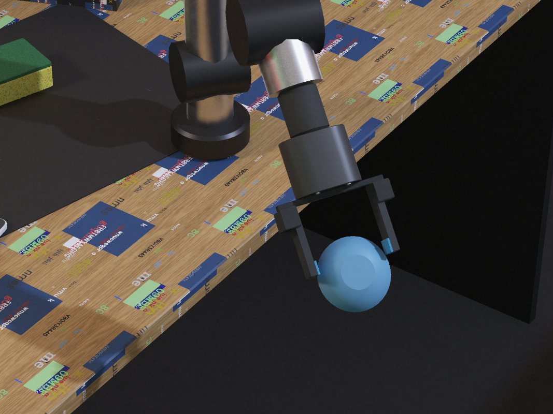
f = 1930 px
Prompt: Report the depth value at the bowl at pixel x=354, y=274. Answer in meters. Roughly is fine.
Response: 1.9

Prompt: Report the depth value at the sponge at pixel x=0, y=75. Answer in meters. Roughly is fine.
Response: 2.5

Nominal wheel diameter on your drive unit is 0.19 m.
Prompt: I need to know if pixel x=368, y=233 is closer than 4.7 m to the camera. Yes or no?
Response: Yes.

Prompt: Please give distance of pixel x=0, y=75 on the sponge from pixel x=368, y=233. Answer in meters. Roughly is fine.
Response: 1

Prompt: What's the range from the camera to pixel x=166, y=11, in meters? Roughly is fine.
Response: 2.7

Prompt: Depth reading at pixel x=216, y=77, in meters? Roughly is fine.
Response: 2.3

